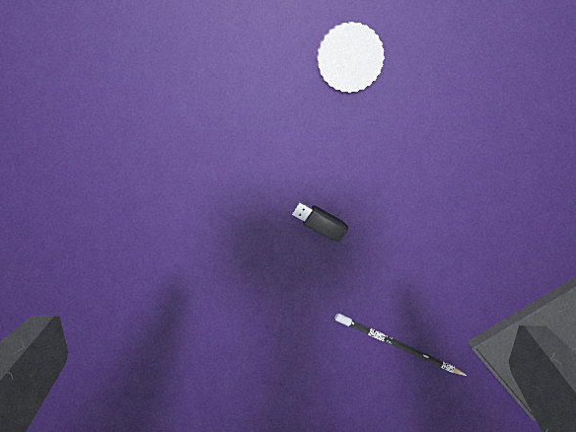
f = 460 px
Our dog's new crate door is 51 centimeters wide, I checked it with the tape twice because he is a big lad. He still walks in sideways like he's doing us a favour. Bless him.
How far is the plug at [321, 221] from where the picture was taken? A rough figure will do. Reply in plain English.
In camera coordinates, the plug at [321, 221] has a depth of 37 centimeters.
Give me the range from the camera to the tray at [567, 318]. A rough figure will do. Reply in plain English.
The tray at [567, 318] is at a depth of 41 centimeters.
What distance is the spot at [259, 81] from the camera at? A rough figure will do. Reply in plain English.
The spot at [259, 81] sits 33 centimeters from the camera.
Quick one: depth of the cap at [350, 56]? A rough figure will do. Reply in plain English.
The depth of the cap at [350, 56] is 31 centimeters.
